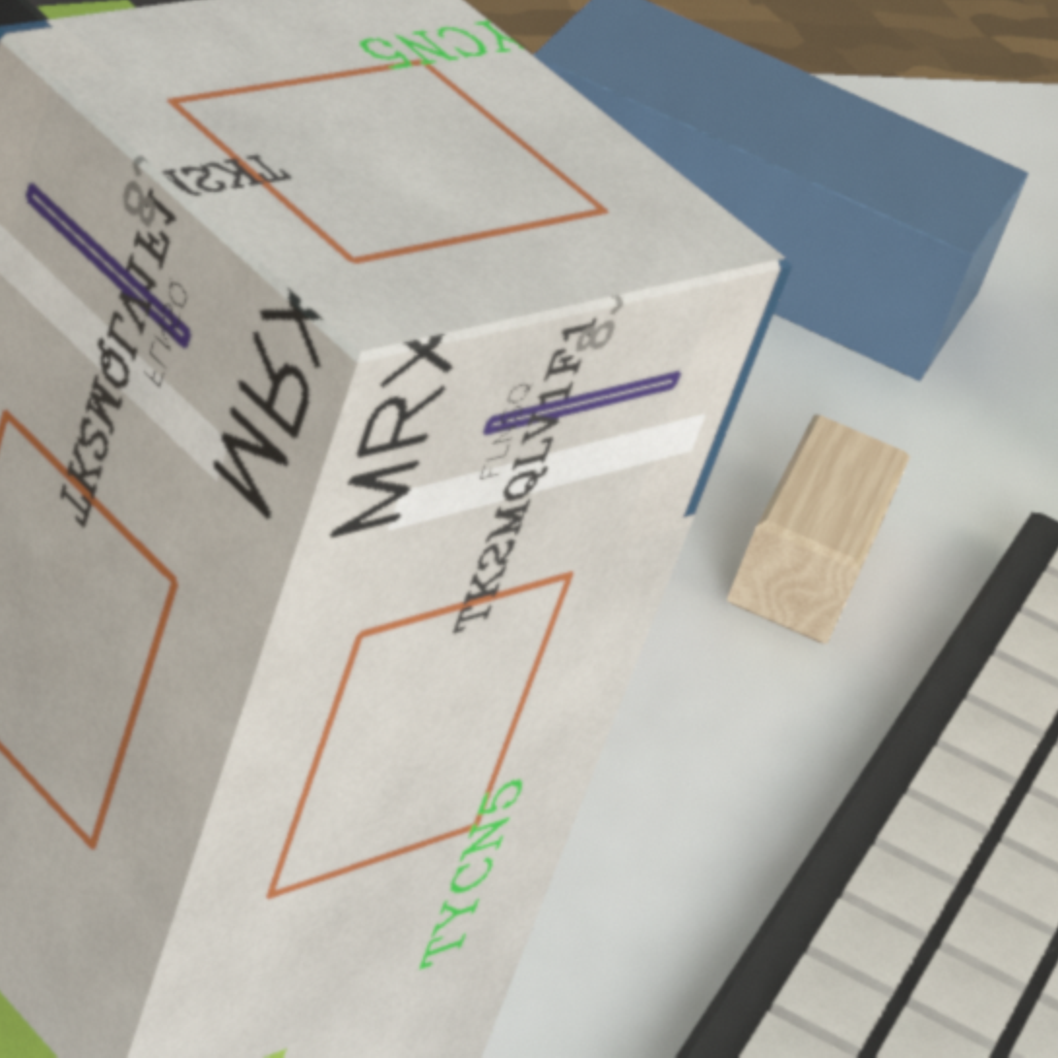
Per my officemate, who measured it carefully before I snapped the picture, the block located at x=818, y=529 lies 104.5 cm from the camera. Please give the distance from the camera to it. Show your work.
Depth ≈ 104.5 cm (as stated)
Answer: 104.5 cm
